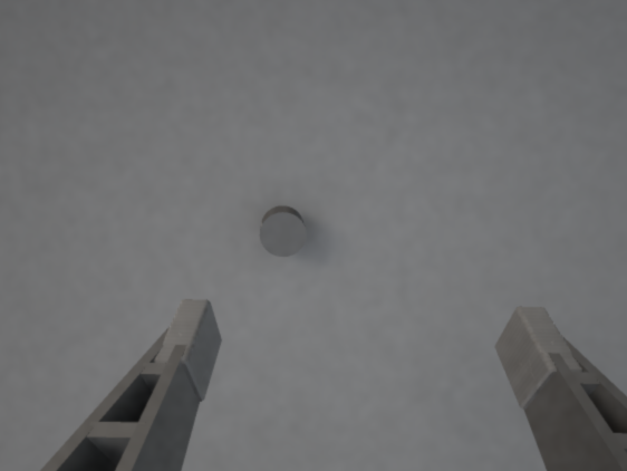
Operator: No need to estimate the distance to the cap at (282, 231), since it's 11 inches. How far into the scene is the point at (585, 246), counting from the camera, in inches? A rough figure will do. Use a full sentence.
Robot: The range from the camera to the point at (585, 246) is 14 inches.
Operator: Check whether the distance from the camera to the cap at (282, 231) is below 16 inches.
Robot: yes
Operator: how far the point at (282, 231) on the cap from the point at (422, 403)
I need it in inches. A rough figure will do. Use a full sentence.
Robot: Taking depth into account, the point at (282, 231) on the cap and the point at (422, 403) are 11 inches apart.
